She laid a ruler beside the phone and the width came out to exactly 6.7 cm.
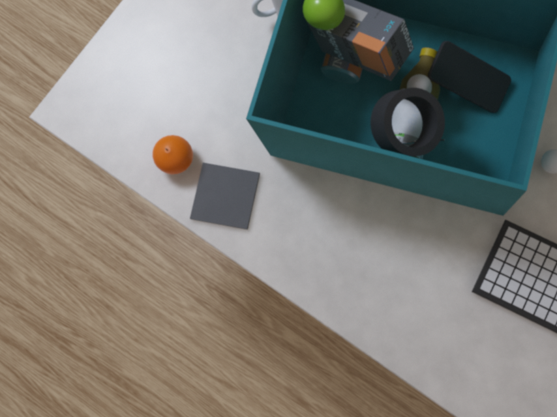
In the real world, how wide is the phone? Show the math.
Real size = 6.7 cm (given)
No estimate is needed, so the answer is 6.7 cm.
